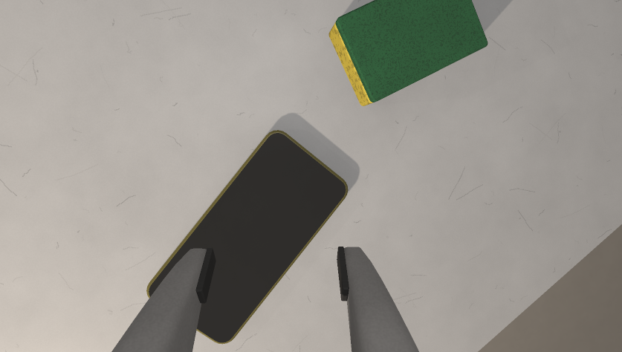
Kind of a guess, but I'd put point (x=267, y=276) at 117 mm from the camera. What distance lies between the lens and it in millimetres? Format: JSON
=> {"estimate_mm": 243}
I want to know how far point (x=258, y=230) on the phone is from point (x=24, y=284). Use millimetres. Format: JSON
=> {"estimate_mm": 163}
